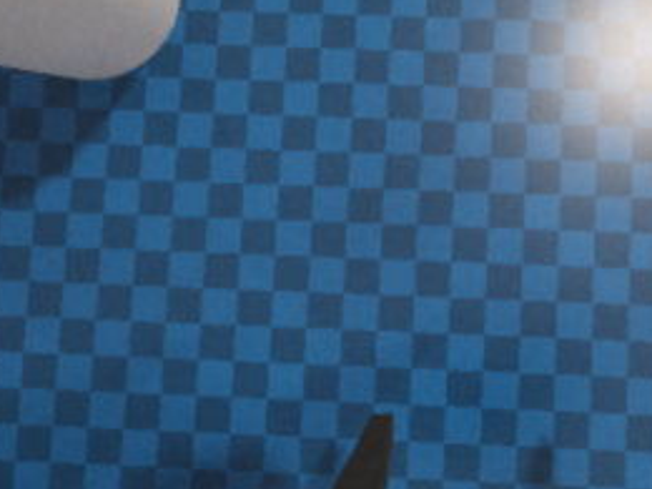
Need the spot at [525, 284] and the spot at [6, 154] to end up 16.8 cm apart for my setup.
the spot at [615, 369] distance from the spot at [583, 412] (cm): 1.8
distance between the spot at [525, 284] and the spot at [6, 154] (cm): 18.9
